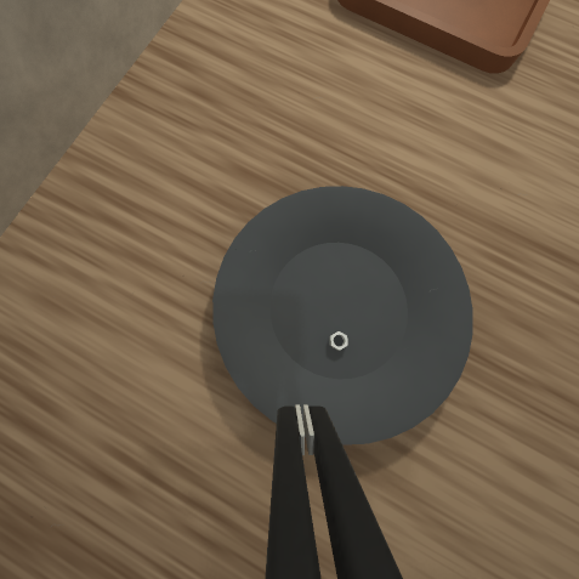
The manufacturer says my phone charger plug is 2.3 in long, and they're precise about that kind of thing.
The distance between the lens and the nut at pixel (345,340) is 7.8 in.
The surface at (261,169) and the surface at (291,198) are 1.5 in apart.
